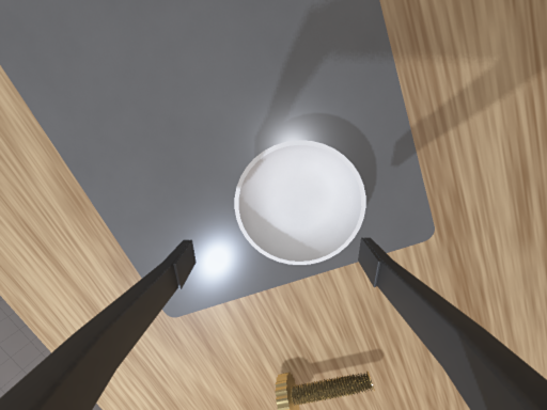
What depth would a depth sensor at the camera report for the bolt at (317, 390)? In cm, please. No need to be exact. Its depth is about 21 centimetres.
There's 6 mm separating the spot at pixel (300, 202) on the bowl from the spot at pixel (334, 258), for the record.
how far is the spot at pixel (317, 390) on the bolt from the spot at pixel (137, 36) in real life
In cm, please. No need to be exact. They're about 33 centimetres apart.
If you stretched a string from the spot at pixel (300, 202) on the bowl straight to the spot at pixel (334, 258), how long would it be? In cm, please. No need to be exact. Roughly 6 centimetres. The 6 mm figure must have the wrong number or unit.
